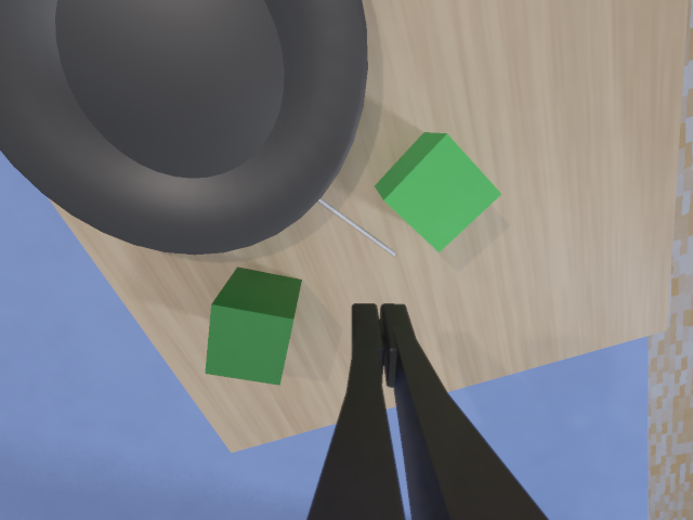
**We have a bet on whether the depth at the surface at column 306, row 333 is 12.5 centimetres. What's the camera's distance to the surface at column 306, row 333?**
~23.1 centimetres

